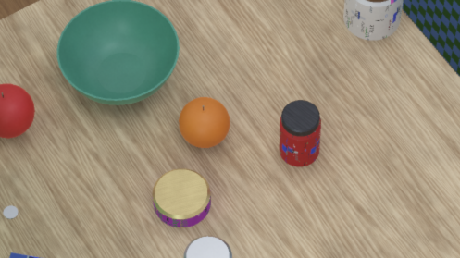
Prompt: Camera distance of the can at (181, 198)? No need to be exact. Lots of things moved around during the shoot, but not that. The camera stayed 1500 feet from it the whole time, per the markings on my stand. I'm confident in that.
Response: Roughly 7 feet. The 1500 feet figure must have the wrong number or unit.

